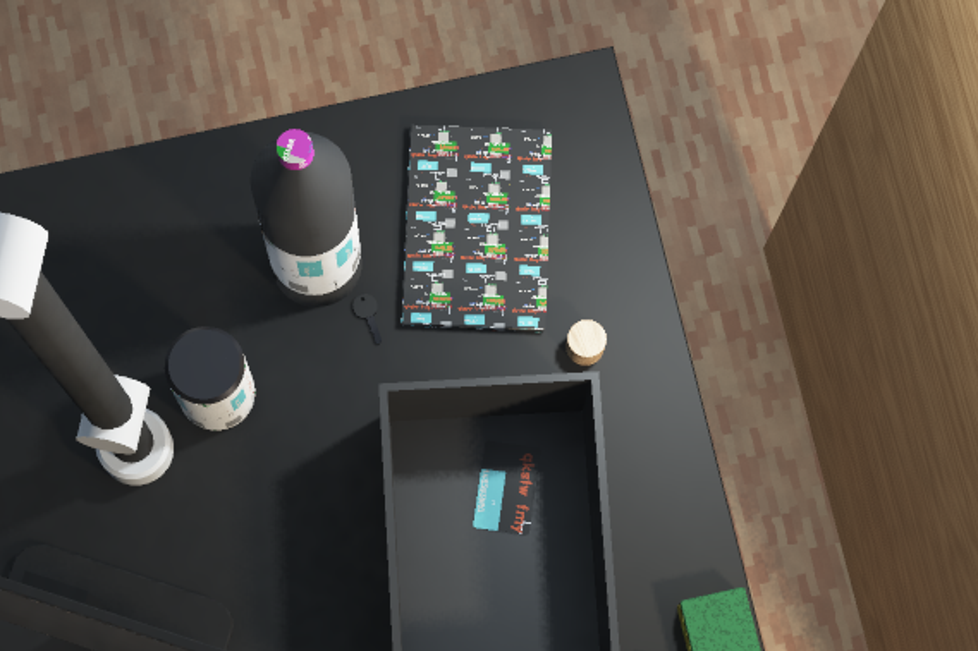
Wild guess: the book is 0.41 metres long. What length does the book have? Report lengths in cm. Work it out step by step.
Depth: about 195.7 cm
Endpoints: (473, 329), (480, 128)
Apparent size = sqrt((480 - 473)^2 + (329 - 128)^2) = 201 px
Focal length: about 2000 px
Actual size = depth * apparent size / focal length = 195.7 * 201 / 2000 = 19.7 cm
